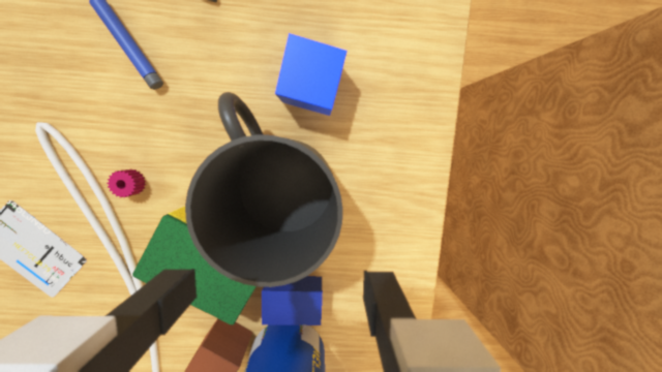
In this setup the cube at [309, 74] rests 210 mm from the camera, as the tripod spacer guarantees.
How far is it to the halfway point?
105 mm.
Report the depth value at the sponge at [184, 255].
234 mm.
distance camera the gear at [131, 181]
245 mm.
